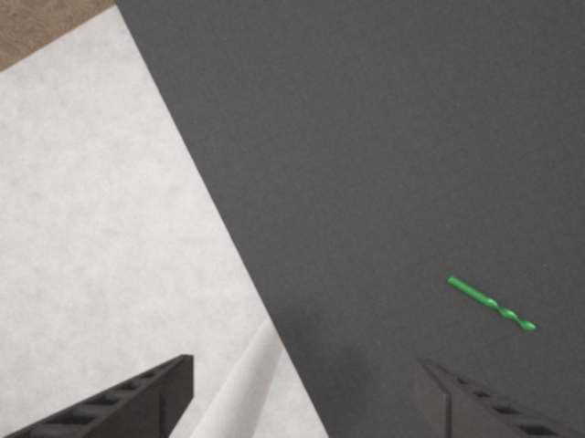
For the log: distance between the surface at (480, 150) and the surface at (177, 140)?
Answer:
1.135m
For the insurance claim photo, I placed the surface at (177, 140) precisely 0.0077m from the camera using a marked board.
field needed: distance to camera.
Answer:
About 1.262m, going by the photo. Is 0.0077m a typo?
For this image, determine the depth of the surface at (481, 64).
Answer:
0.306m
